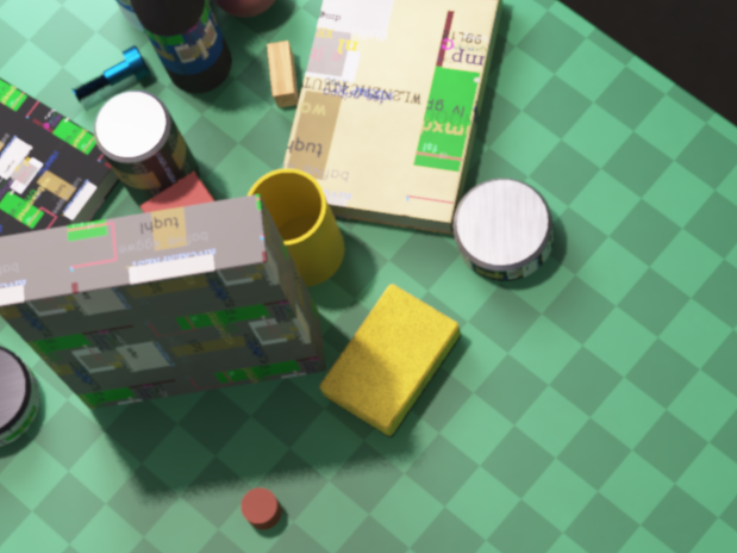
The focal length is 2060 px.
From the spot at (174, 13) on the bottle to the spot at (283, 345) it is 30 cm.
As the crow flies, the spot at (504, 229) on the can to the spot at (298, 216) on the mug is 19 cm.
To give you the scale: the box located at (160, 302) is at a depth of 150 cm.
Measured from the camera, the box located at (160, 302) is 150 cm away.
